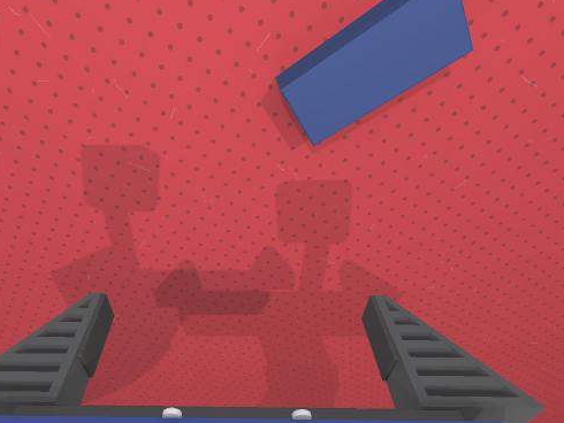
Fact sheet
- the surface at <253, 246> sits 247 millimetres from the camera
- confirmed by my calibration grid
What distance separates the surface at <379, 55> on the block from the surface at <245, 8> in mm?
64 millimetres
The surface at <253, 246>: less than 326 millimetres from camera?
yes
